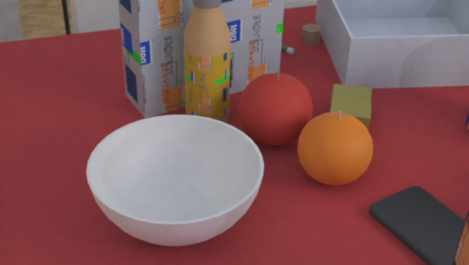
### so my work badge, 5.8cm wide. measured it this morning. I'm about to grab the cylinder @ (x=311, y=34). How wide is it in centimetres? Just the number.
2.4

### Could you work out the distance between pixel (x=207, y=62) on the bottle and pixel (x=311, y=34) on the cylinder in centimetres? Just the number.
25.9

